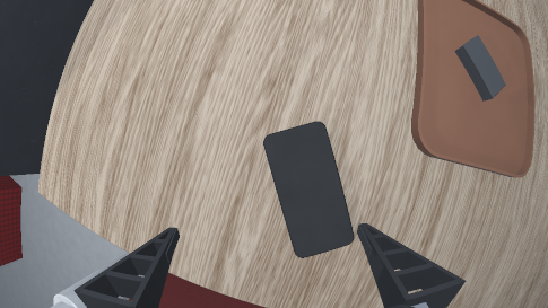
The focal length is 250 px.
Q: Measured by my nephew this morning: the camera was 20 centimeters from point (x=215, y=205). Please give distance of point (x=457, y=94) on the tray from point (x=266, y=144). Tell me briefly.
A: Straight-line distance, point (x=457, y=94) on the tray to point (x=266, y=144): 18.3 centimeters.
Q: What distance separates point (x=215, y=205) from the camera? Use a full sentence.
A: The scene depth at point (x=215, y=205) is 20 centimeters.
